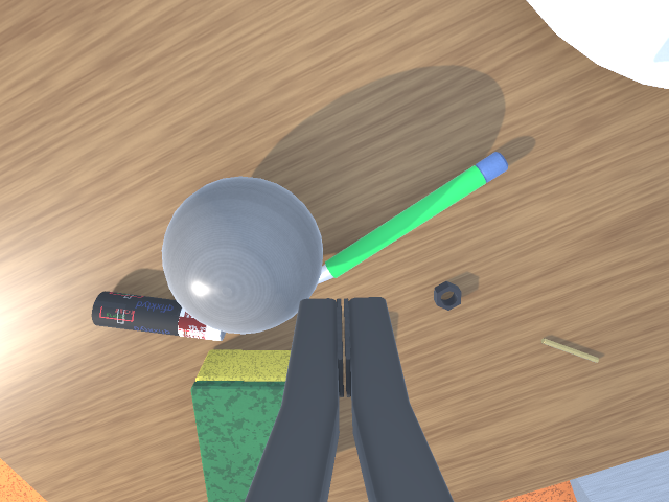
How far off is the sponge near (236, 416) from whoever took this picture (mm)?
207 millimeters.
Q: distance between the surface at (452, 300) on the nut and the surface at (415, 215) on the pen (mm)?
56 millimeters.
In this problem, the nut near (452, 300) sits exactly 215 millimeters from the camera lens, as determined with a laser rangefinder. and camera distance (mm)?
215 millimeters.
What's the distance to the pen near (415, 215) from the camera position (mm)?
190 millimeters.
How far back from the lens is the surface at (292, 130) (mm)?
184 millimeters.
